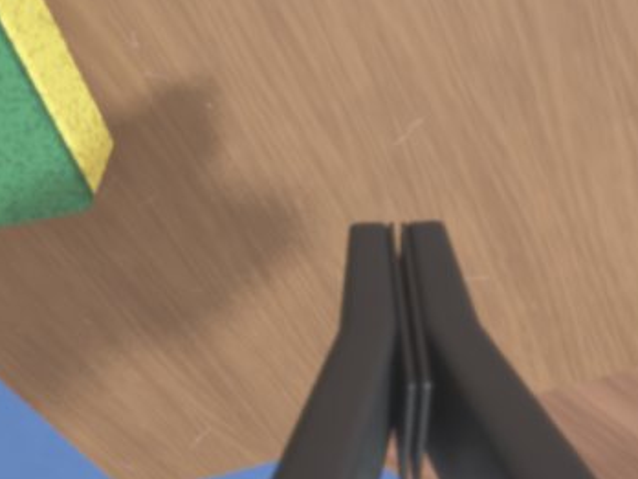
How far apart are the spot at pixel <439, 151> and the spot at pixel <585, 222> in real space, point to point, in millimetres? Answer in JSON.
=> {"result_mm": 59}
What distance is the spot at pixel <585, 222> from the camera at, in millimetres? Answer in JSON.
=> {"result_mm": 270}
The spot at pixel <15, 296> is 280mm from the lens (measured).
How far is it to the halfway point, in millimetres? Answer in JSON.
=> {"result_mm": 140}
